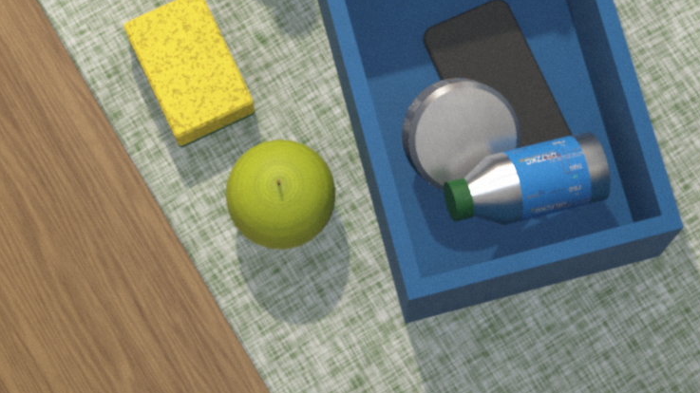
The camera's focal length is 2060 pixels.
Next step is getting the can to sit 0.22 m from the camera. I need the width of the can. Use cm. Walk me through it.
Depth: about 152.2 cm
Edges: (406, 155), (505, 99)
Apparent span = sqrt((505 - 406)^2 + (155 - 99)^2) = 114 px
Real span = depth * apparent span / focal length = 152.2 * 114 / 2060 = 8.4 cm
